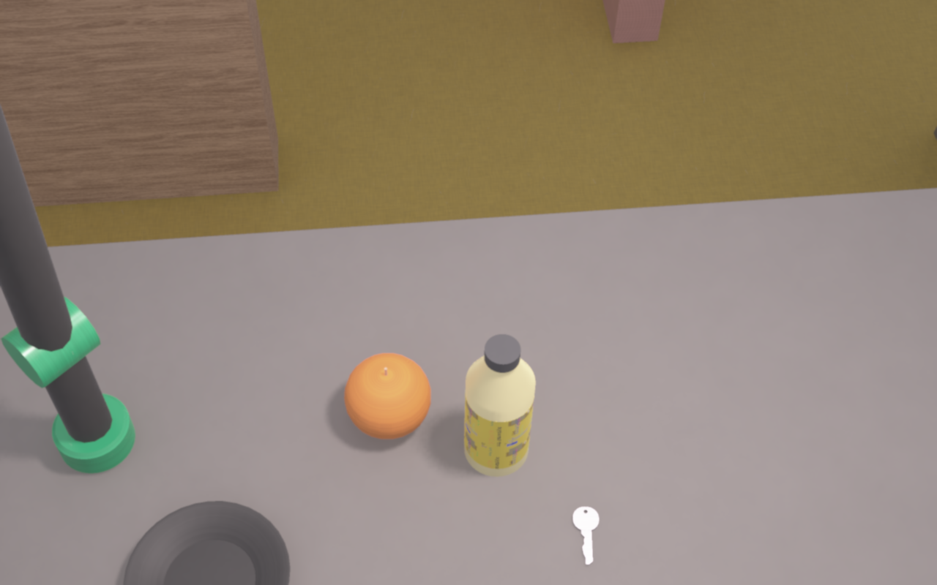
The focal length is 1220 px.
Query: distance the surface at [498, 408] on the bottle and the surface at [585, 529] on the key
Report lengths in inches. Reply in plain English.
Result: That's roughly 6 inches.
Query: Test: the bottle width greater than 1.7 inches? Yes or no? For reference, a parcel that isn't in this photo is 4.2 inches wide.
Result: Yes.
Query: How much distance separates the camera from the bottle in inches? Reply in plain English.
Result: Maybe 40.6 inches.
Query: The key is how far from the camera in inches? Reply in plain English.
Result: It's 43 inches away.
